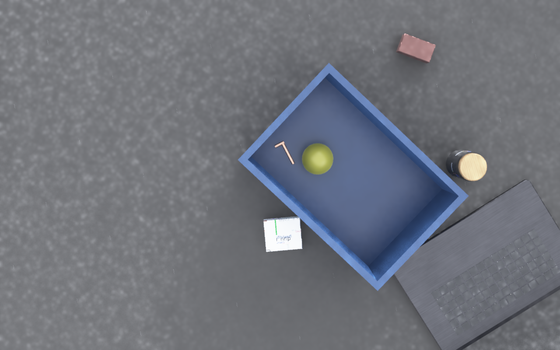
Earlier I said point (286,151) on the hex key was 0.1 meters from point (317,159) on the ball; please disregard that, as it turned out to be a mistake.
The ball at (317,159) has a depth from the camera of 1.74 meters.
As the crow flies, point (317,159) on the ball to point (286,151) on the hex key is 0.09 meters.
